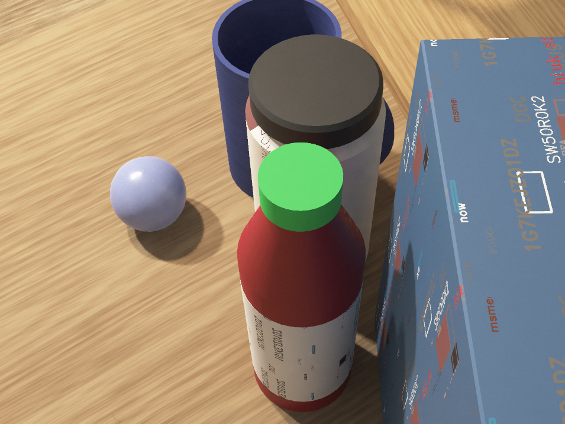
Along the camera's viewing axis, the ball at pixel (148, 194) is 41.6 cm out.
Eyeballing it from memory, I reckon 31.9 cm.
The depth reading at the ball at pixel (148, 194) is 41.6 cm.
